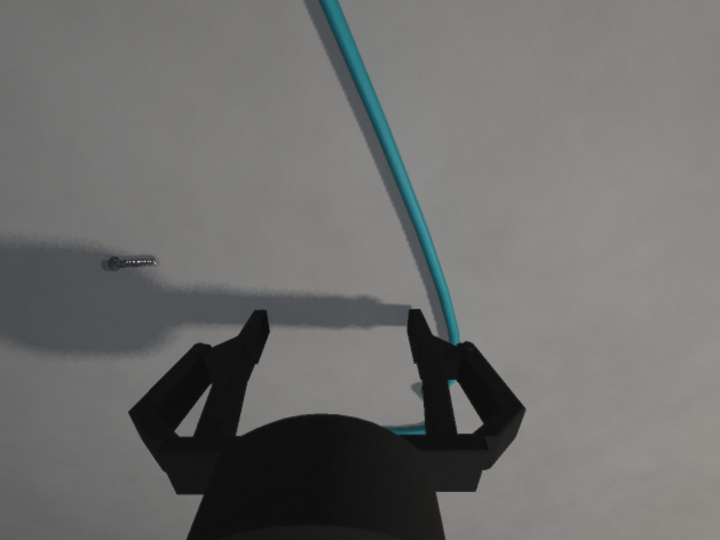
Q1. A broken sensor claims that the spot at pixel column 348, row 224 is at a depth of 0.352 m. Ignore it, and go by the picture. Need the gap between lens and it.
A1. I'd say 0.147 m.

